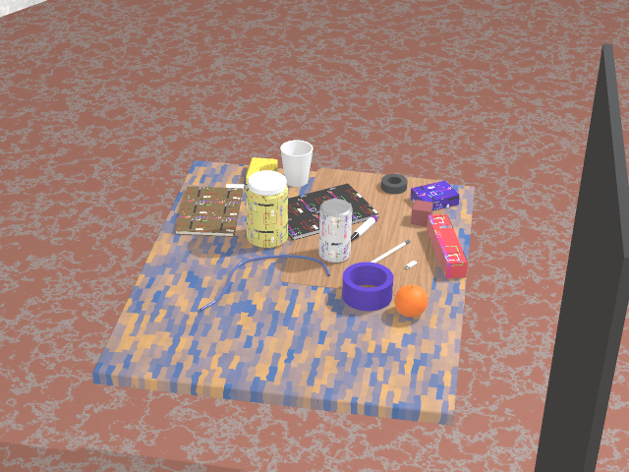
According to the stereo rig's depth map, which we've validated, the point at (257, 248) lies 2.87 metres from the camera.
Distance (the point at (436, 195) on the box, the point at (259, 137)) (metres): 2.4
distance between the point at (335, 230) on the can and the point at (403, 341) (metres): 0.33
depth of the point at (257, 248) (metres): 2.87
